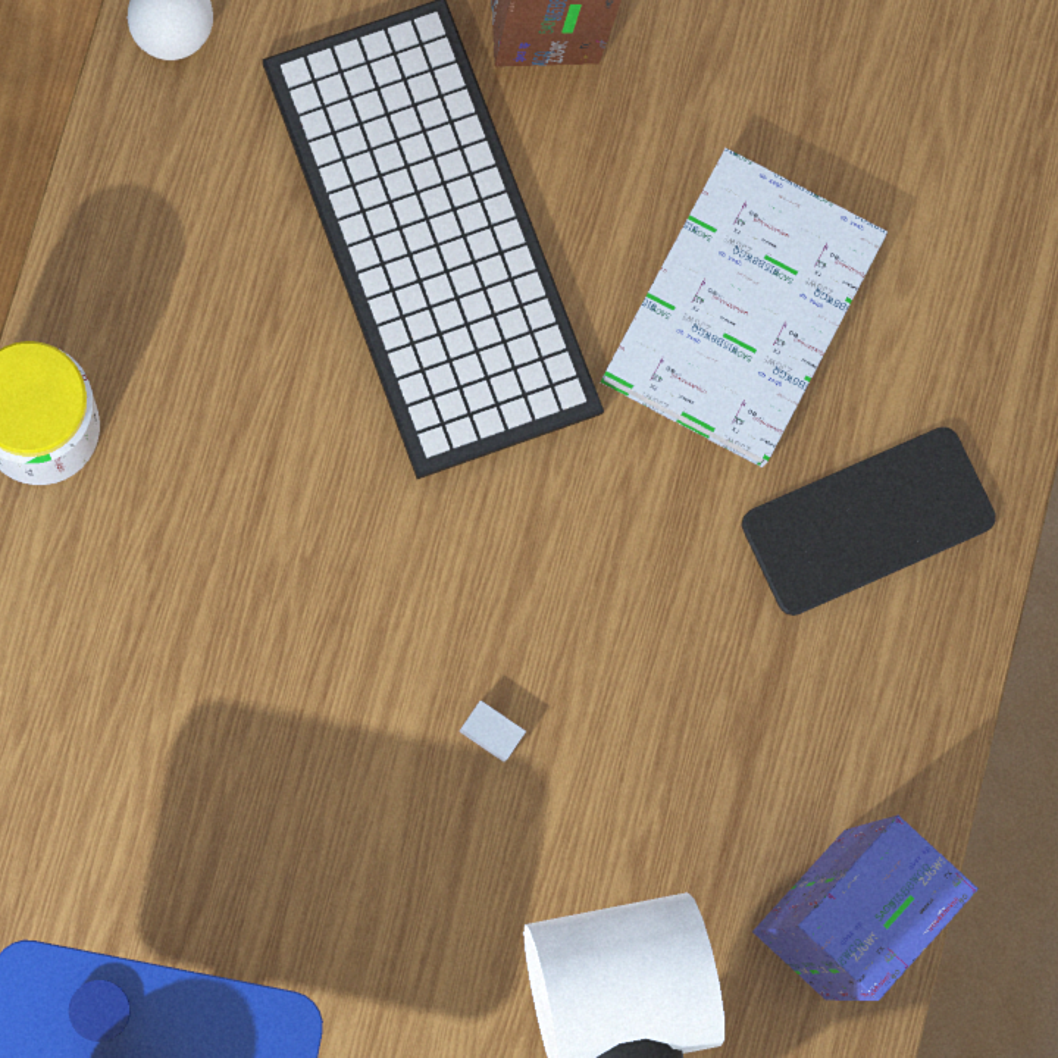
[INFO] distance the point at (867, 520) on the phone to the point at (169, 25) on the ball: 0.56 meters.
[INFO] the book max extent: 0.18 meters.
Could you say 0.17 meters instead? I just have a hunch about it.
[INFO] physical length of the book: 0.18 meters.
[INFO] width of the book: 0.12 meters.
